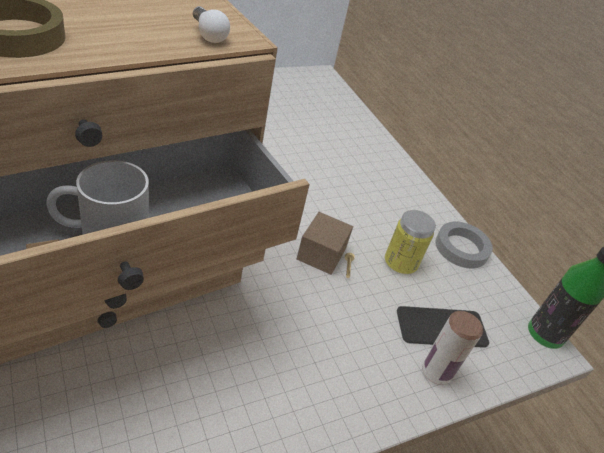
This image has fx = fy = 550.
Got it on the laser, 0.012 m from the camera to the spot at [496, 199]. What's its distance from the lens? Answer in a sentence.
I think there's been a mix-up: it looks like 2.42 m, not 0.012 m.
